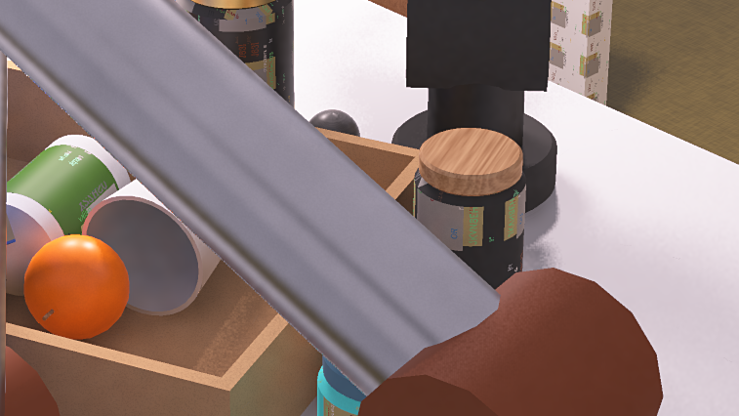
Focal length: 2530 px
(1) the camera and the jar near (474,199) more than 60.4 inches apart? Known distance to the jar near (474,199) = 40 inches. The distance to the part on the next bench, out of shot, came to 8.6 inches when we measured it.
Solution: no
